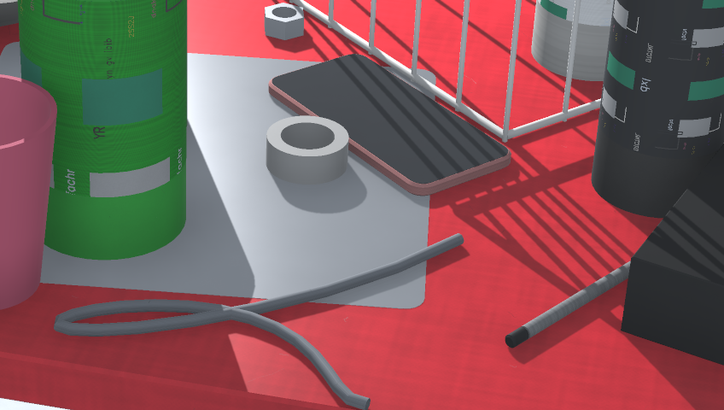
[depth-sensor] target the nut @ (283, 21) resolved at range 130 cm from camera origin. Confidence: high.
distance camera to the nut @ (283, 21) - 130 cm
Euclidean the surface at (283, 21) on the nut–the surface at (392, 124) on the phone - 14.4 cm
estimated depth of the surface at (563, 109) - 122.6 cm
